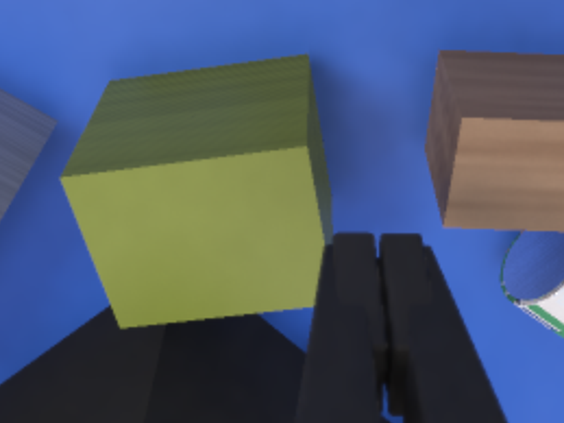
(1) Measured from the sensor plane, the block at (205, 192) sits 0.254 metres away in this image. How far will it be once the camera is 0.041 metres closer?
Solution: 0.213 metres
